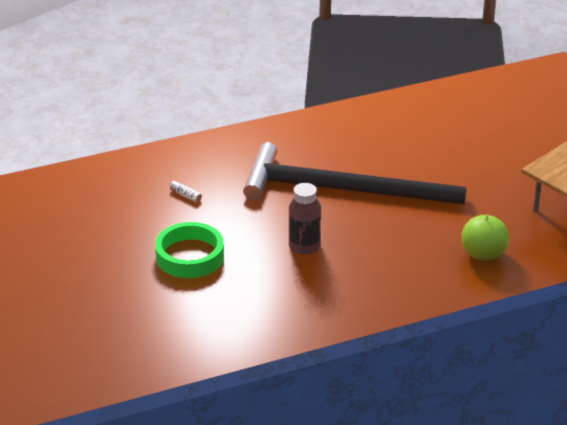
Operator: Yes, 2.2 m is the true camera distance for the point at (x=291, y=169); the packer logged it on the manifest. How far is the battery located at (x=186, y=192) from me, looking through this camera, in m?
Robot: 2.18
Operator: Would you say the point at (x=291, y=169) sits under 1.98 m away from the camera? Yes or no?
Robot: No.
